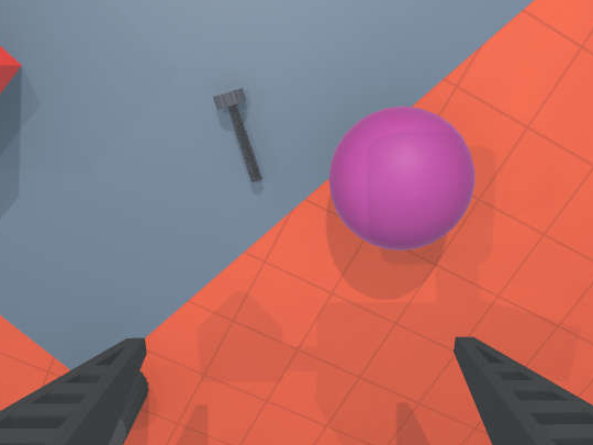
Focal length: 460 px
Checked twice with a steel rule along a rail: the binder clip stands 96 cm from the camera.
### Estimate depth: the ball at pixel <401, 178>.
The z-distance from the camera to the ball at pixel <401, 178> is 14.1 cm.

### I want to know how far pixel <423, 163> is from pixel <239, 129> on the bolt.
The Euclidean distance from pixel <239, 129> on the bolt to pixel <423, 163> measures 7.5 cm.

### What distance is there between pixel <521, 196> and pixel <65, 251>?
Straight-line distance, pixel <521, 196> to pixel <65, 251>: 20.2 cm.

